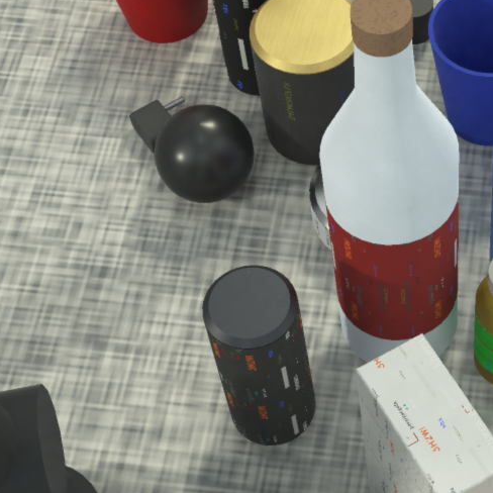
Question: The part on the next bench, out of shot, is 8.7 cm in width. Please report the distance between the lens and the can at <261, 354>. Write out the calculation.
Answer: True span ≈ 5.1 cm
Edges: (217, 366), (305, 344)
Span in pixels = √((305 - 217)² + (366 - 344)²) = 91 px
Focal length ≈ 1460 px
Depth = focal length · true span / span in pixels = 1460 · 5.1 / 91 = 81.8 cm
